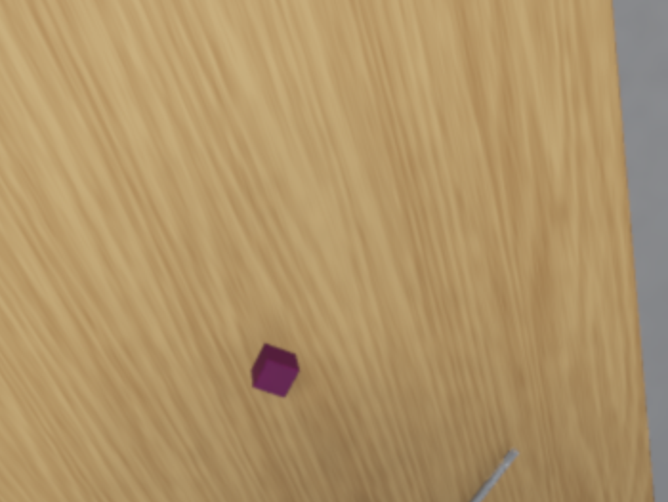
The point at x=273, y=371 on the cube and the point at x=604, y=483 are 0.246 m apart.
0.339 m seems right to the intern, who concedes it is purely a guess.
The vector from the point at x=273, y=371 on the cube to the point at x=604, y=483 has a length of 0.246 m.
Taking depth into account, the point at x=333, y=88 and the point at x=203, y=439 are 0.207 m apart.
